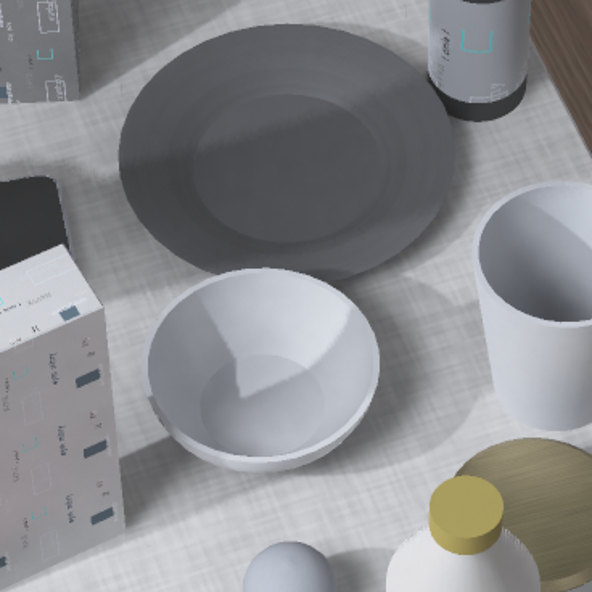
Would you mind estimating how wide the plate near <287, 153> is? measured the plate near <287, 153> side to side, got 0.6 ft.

0.6 ft

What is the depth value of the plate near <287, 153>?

6.6 ft

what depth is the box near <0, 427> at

5.7 ft

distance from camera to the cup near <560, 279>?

6.2 ft

